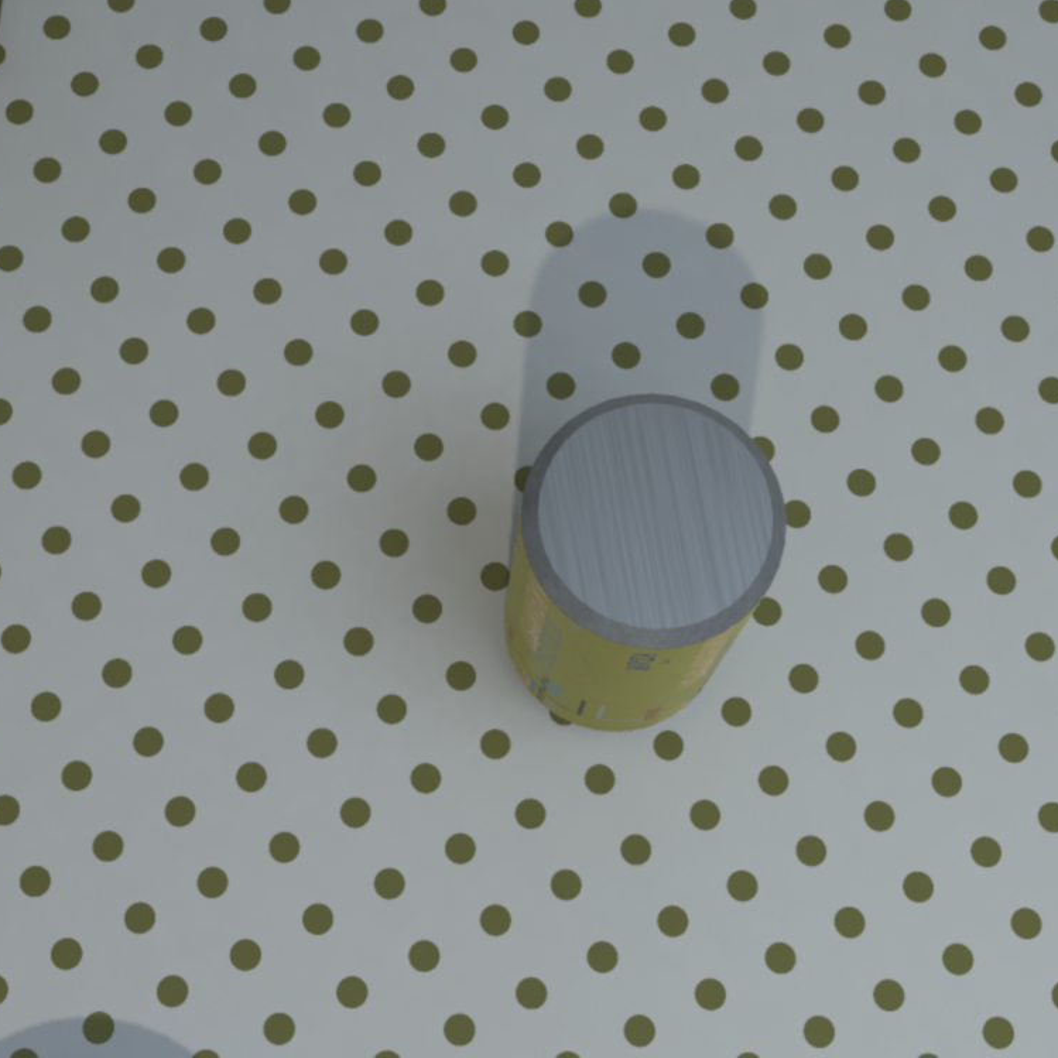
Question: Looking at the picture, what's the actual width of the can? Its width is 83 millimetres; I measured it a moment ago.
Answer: 83 millimetres

